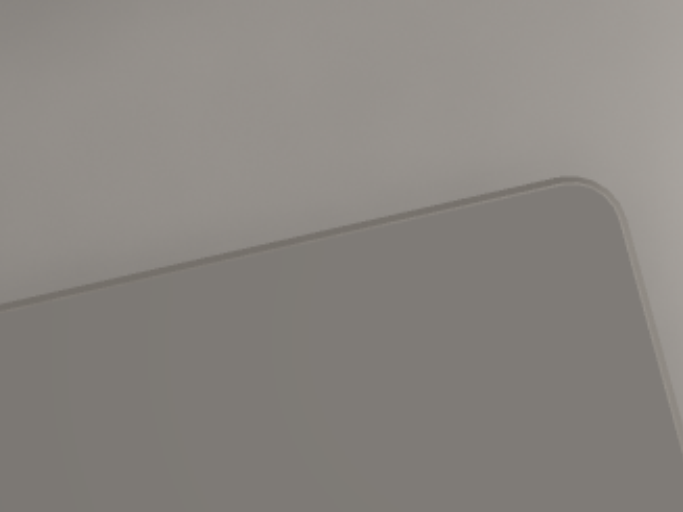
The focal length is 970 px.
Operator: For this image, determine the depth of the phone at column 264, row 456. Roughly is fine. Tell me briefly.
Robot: 0.17 metres.
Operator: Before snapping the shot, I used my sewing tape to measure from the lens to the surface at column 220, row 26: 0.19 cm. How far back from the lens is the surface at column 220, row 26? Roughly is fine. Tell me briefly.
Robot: About 0.19 metres, going by the photo. Is 0.19 cm a typo?
